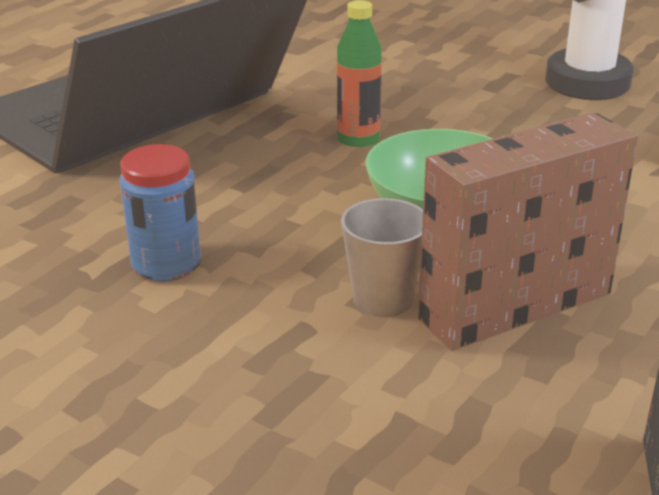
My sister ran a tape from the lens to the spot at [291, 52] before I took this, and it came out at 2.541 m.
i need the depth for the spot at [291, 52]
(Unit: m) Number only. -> 2.541
